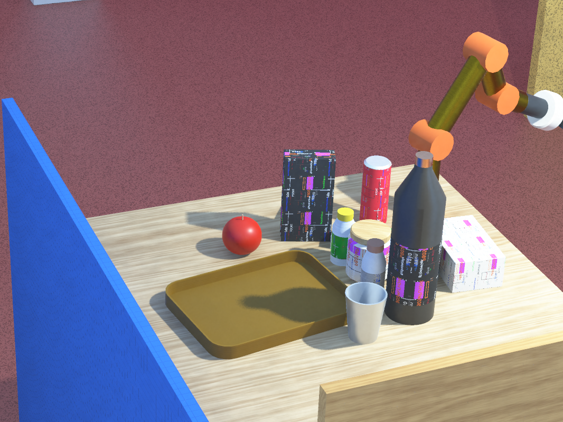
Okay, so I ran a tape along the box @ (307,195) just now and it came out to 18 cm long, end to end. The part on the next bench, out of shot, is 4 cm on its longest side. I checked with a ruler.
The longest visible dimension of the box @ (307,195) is 18 cm.
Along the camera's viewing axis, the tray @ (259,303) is 263 cm out.
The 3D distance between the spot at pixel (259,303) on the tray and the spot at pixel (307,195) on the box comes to 26 cm.
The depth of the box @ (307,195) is 278 cm.
